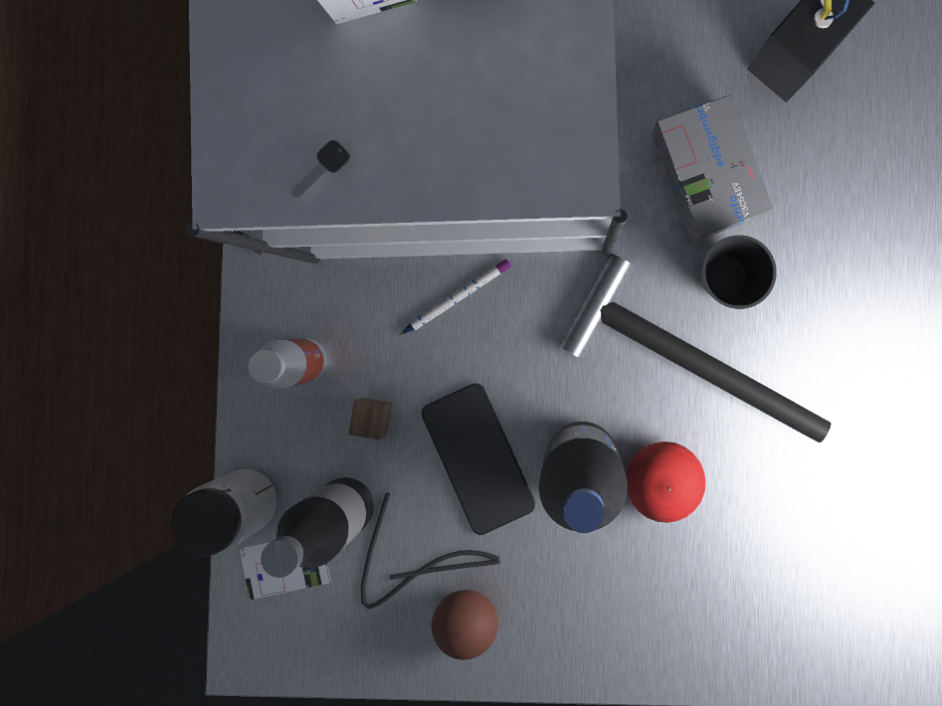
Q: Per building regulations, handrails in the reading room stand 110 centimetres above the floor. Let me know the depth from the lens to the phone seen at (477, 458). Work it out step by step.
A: Real size ≈ 14.5 cm
Edges: (449, 395), (507, 523)
Size in pixels = √((507 - 449)² + (523 - 395)²) = 141 px
Focal length ≈ 1000 px
Depth = focal length · real size / size in pixels = 1000 · 14.5 / 141 = 102.8 cm
